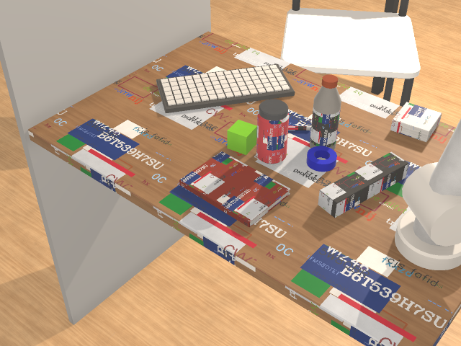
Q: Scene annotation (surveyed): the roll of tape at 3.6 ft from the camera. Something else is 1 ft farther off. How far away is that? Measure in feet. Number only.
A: 4.6
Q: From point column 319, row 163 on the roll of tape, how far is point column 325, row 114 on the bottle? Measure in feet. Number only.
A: 0.3
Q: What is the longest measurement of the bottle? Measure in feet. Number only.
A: 0.4
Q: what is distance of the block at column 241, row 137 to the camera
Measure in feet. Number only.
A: 3.7
